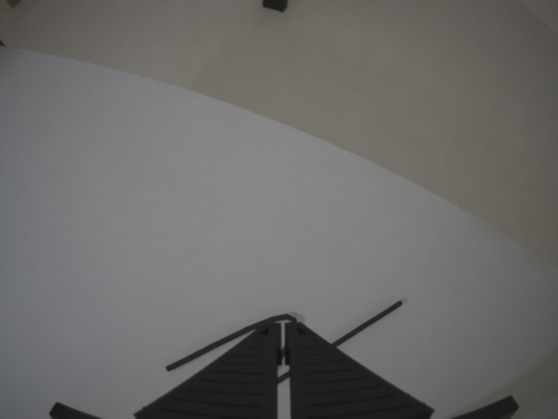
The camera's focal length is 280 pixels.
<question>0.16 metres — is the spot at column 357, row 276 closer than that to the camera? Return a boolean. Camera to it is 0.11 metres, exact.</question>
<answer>true</answer>
